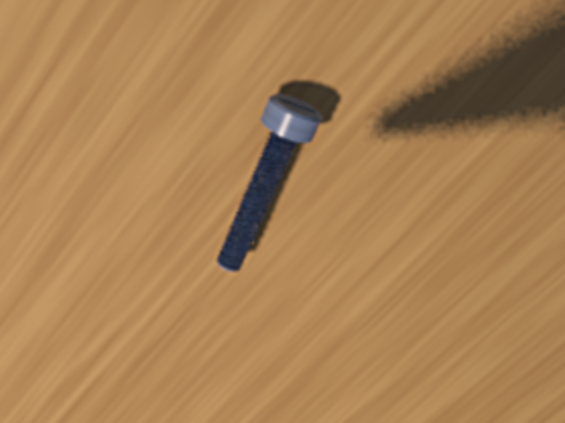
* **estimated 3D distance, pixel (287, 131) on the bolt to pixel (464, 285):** 8 cm
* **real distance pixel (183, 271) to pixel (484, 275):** 9 cm
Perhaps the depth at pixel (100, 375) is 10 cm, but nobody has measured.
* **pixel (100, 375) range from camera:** 24 cm
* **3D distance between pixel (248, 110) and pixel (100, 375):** 10 cm
